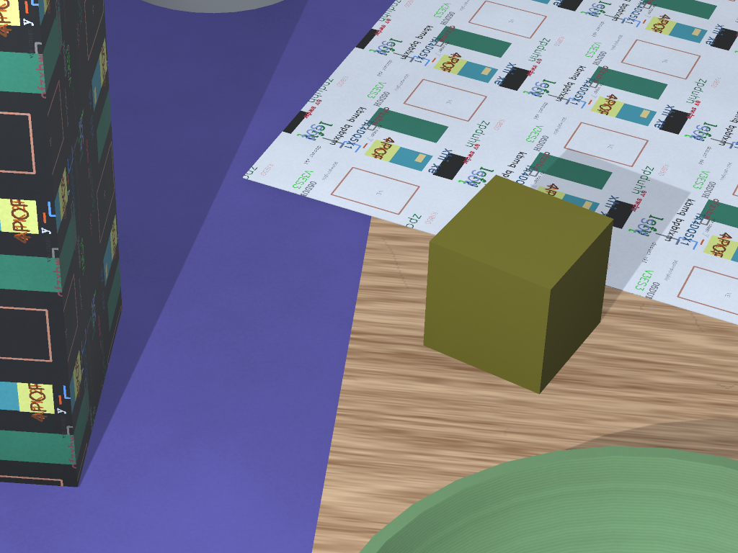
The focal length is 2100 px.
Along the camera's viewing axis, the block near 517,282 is 512 mm out.
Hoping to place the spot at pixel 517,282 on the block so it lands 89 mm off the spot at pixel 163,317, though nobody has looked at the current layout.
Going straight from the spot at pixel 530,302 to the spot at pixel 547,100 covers 133 mm.
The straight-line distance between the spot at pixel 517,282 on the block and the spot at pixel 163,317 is 98 mm.
